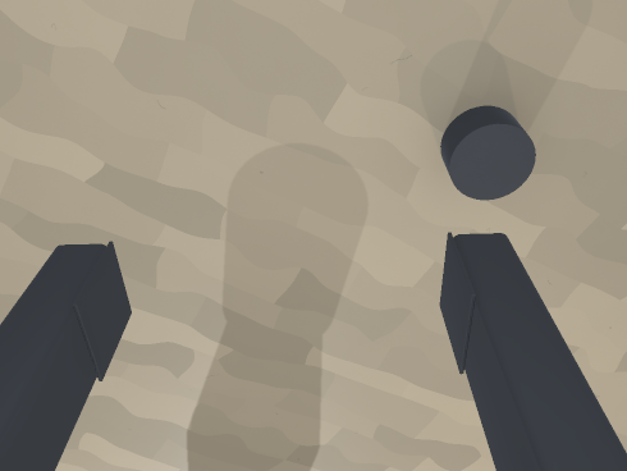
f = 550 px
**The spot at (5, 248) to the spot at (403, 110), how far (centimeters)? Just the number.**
19.4

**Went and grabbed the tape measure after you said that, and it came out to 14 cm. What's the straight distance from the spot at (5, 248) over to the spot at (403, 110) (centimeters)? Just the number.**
14

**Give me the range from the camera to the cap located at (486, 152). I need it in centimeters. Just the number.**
15.1

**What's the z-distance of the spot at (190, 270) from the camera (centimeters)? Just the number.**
19.1

